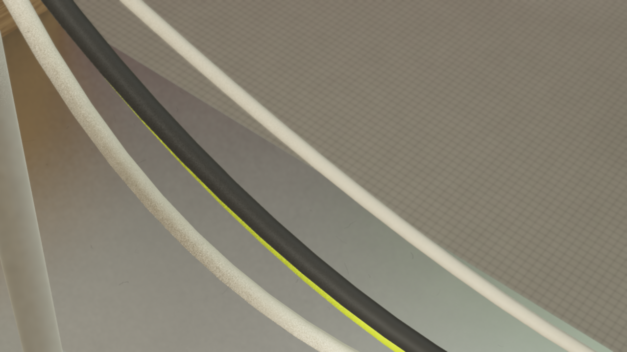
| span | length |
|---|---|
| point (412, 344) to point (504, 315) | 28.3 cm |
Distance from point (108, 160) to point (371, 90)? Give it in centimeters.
142.5 cm
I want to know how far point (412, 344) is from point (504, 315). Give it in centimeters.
28.3 cm
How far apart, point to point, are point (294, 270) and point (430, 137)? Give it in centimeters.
136.6 cm
